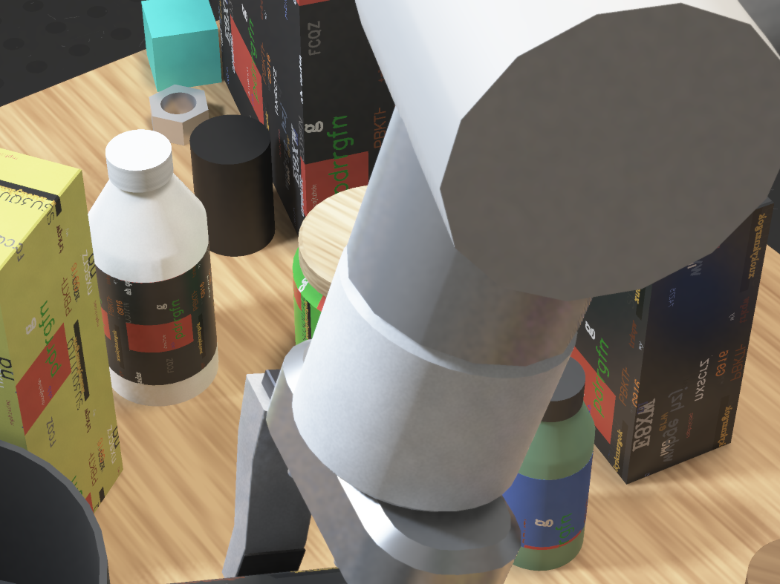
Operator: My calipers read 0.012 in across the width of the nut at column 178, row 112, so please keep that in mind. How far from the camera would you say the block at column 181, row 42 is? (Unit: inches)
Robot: 44.1 in.
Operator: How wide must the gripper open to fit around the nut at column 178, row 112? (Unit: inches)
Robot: About 1.3 in, going by the photo. Is 0.012 in a typo?
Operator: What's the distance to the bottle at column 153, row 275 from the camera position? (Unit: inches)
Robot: 35.1 in.
